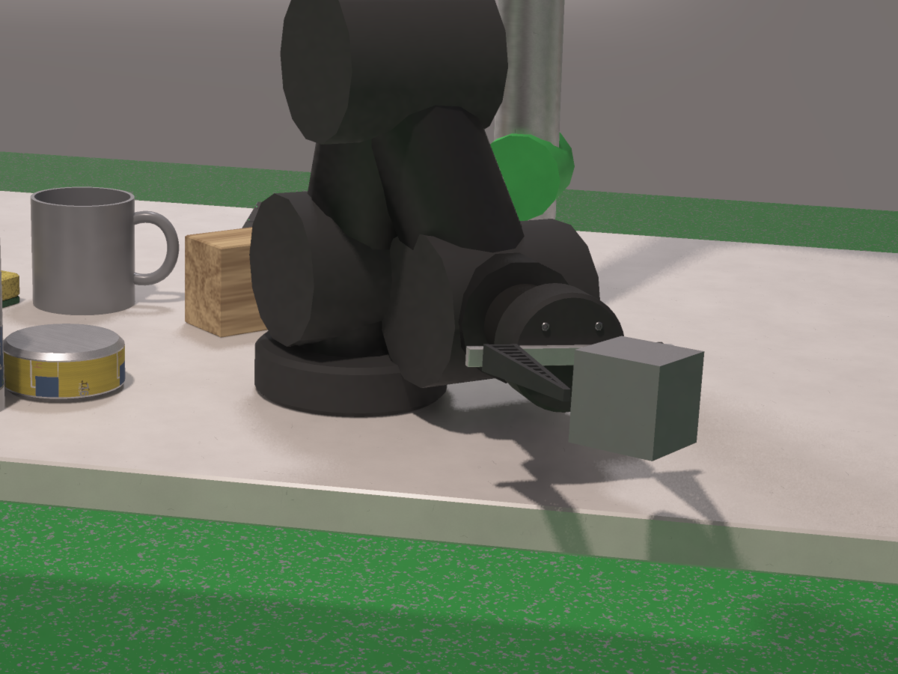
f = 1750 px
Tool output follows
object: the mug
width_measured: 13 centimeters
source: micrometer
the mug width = 13 centimeters.
